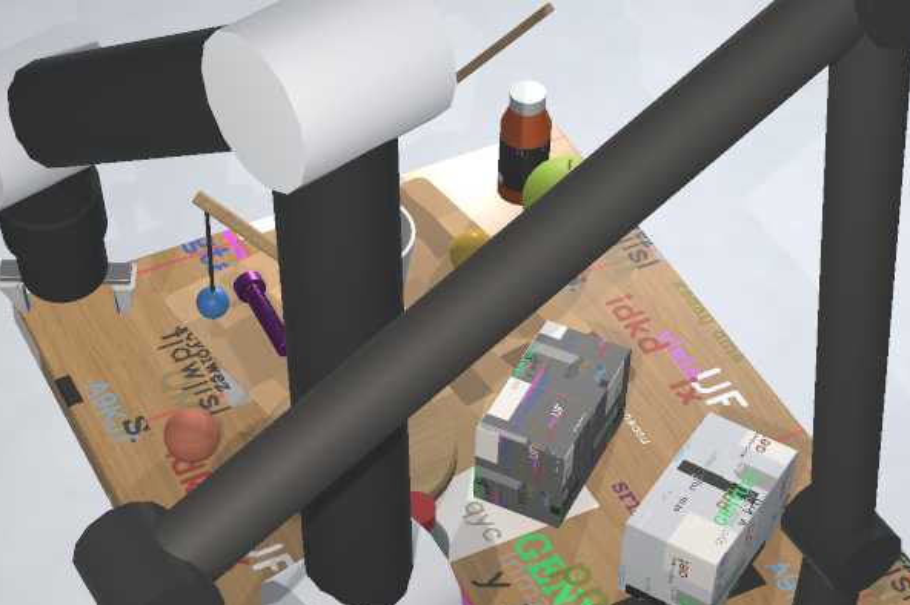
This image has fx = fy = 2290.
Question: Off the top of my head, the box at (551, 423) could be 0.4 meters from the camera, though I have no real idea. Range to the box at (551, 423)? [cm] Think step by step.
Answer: Actual size ≈ 14.5 cm
Edges: (501, 505), (599, 340)
Size in pixels = √((599 − 501)² + (505 − 340)²) = 192 px
Depth = focal length × actual size ÷ size in pixels = 2290 × 14.5 ÷ 192 = 172.9 cm
